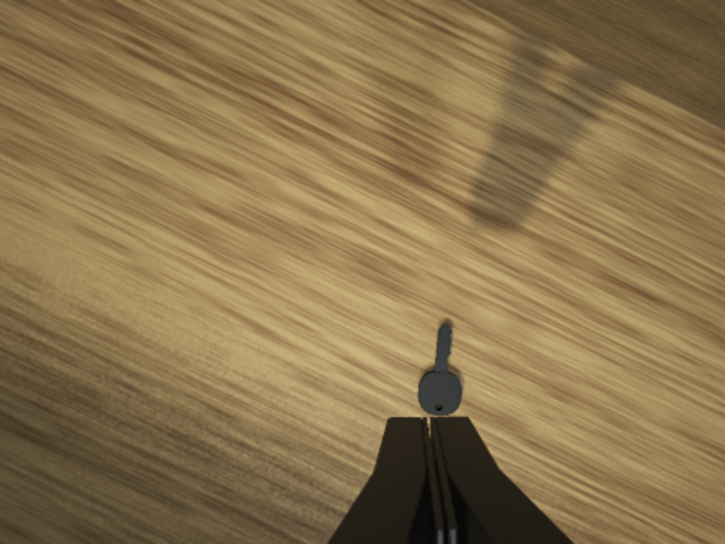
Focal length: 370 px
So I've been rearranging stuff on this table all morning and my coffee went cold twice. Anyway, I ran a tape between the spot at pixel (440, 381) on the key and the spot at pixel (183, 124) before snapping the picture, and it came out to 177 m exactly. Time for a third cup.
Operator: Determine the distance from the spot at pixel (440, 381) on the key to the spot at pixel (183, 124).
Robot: Roughly 177 mm. The 177 m figure must have the wrong number or unit.
